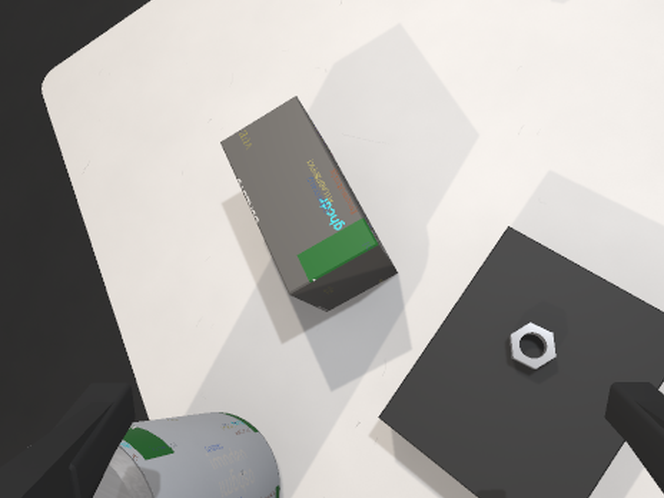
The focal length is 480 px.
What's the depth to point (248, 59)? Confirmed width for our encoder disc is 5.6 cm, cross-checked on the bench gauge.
roughly 32.5 cm

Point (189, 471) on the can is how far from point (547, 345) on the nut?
roughly 14.7 cm

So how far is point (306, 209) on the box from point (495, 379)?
roughly 10.9 cm

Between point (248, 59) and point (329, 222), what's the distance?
roughly 17.1 cm

